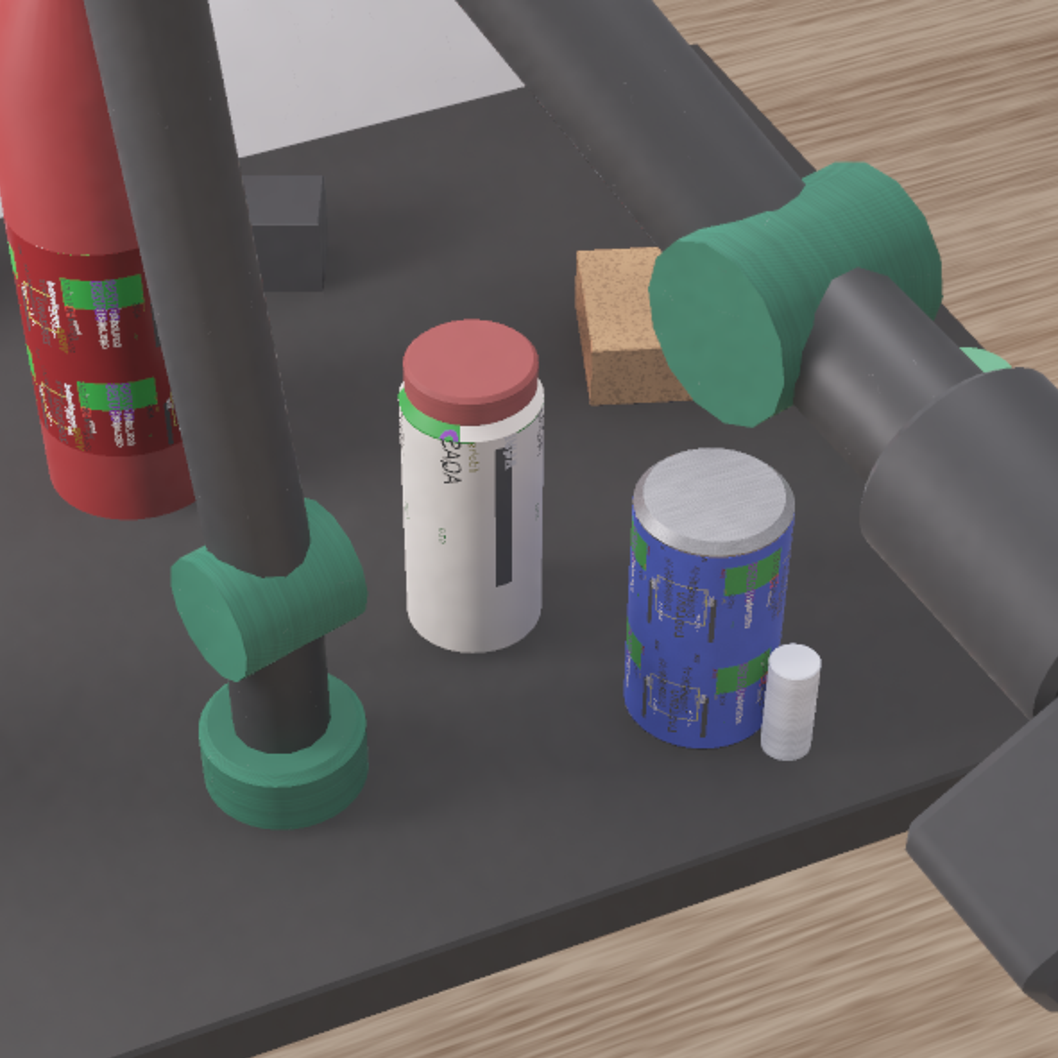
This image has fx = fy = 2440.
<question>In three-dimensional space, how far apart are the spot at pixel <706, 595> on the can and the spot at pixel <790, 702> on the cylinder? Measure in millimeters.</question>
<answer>71</answer>
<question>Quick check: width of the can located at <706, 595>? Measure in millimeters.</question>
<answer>63</answer>
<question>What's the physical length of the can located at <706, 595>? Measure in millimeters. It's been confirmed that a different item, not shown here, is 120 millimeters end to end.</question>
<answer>132</answer>
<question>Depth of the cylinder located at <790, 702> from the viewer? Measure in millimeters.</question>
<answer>1029</answer>
